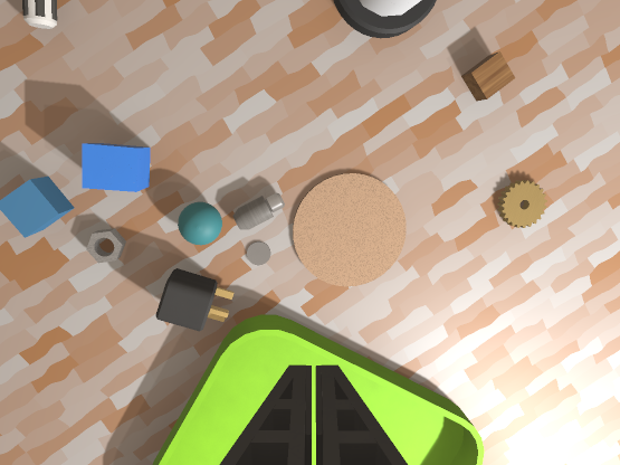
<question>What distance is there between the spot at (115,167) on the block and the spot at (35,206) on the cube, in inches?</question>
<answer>Approx. 2.9 in</answer>
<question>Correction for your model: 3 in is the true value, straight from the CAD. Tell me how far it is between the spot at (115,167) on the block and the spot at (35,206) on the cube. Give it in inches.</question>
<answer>3 in</answer>
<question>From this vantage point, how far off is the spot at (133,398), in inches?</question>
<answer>Approx. 17.7 in</answer>
